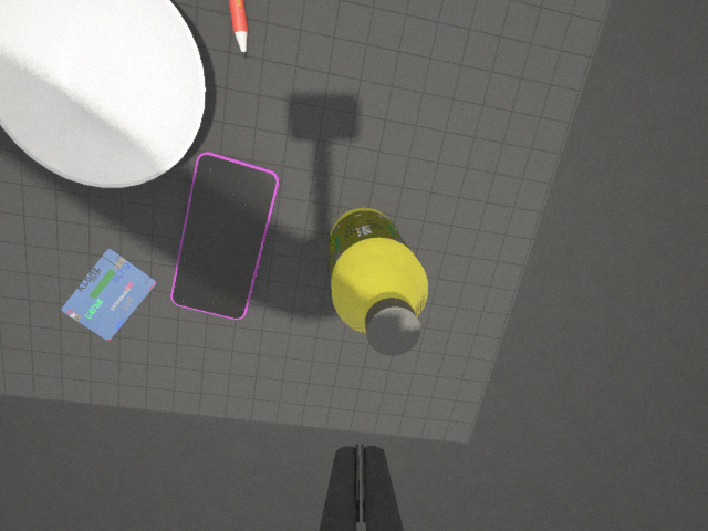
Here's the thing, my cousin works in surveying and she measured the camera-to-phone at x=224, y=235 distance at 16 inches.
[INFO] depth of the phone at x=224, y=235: 16 inches.
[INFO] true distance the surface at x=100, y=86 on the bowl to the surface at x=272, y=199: 7 inches.
